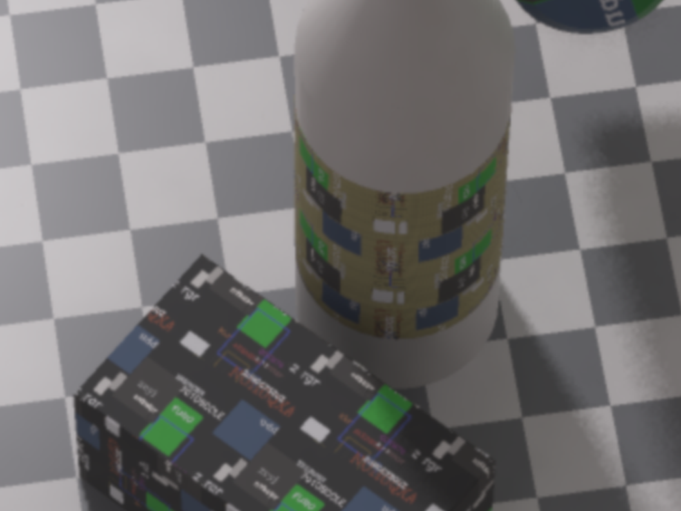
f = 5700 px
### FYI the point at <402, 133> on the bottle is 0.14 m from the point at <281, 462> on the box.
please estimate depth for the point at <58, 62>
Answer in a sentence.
That's 2.11 m.

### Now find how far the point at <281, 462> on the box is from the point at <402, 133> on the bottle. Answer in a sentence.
No need to estimate: it's 0.14 m.

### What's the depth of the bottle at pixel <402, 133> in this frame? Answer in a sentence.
The camera is 1.89 m from the bottle at pixel <402, 133>.

